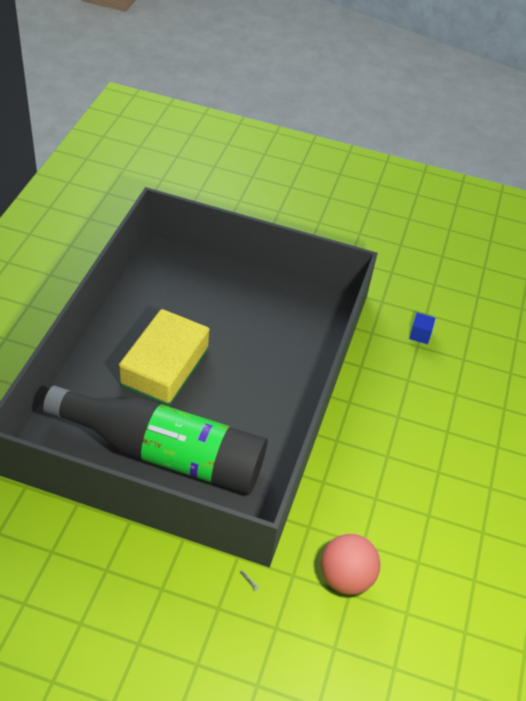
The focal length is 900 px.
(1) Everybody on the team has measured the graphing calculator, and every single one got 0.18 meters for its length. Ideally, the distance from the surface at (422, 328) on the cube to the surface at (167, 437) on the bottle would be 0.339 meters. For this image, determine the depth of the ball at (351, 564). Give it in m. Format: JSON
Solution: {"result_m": 0.832}
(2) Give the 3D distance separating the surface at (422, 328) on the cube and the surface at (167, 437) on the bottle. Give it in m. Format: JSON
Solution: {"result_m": 0.353}
